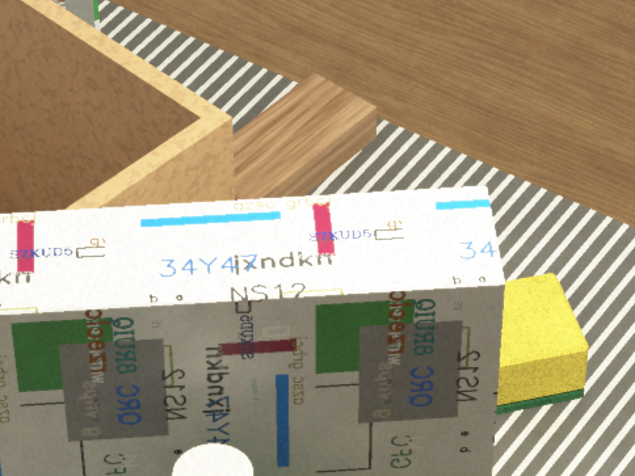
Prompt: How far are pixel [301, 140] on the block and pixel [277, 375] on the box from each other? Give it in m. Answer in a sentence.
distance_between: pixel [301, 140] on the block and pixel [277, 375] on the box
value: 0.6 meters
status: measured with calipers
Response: A string stretched from pixel [301, 140] on the block to pixel [277, 375] on the box would measure 0.6 meters.

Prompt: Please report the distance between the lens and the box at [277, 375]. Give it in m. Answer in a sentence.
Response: The camera is separated from the box at [277, 375] by 1.414 meters.

